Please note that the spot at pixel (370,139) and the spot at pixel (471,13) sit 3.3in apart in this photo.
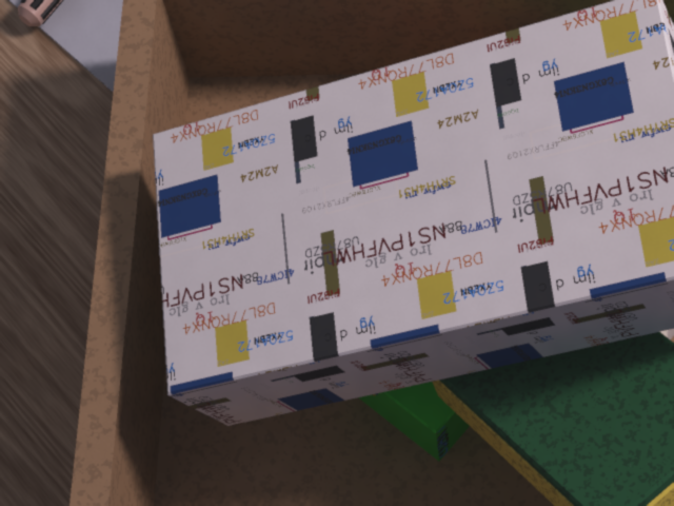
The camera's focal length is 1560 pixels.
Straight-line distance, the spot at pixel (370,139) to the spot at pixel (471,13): 3.3in.
